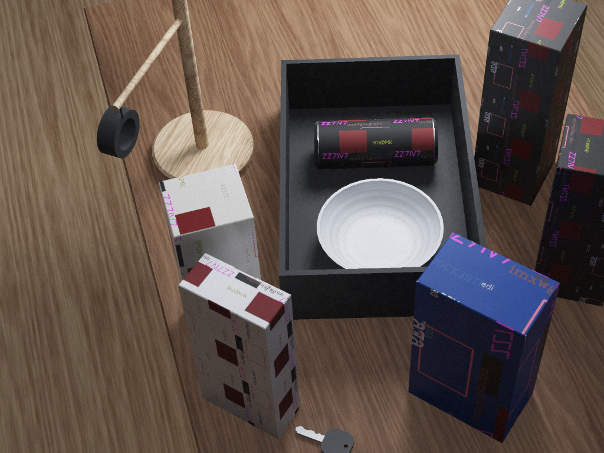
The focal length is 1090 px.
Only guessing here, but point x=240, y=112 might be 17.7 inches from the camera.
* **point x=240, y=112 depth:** 50.6 inches
